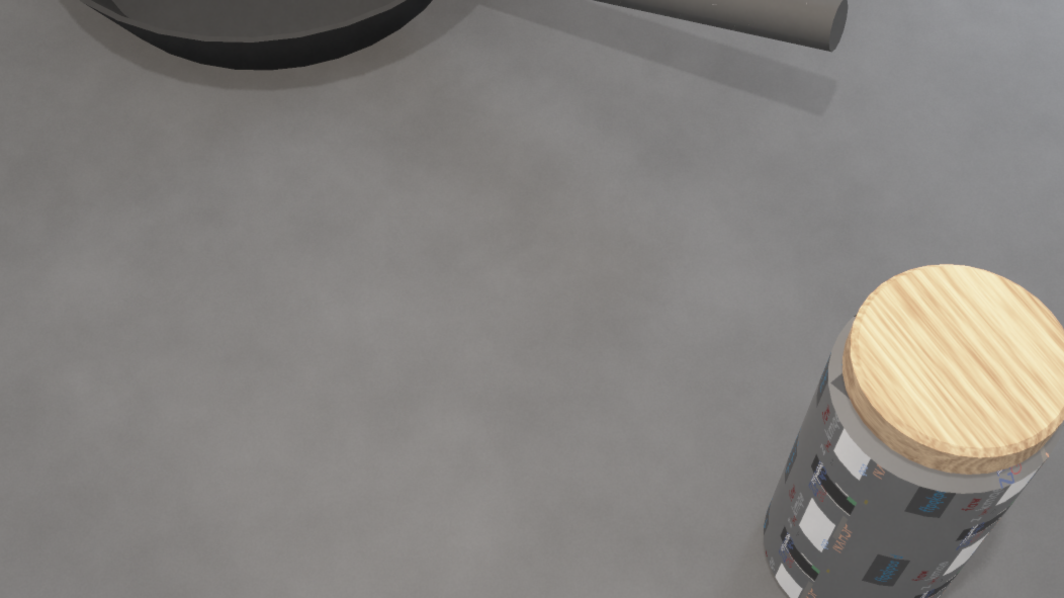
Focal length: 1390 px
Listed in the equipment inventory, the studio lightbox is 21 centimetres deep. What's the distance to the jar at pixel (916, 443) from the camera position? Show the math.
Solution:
True size: about 6.9 cm
Edge pixels: (821, 377), (1001, 516)
Size in the image = sqrt((1001 - 821)^2 + (516 - 377)^2) = 227 px
Distance = focal length * true size / size in the image = 1390 * 6.9 / 227 = 42.3 cm
